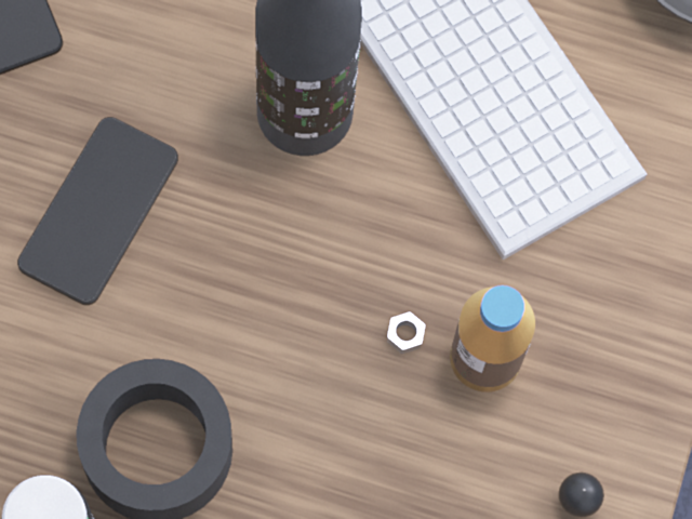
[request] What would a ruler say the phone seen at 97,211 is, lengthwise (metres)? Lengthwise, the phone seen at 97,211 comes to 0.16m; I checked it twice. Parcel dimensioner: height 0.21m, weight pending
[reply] 0.16 m
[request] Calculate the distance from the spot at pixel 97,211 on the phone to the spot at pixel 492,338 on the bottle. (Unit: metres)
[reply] ~0.37 m
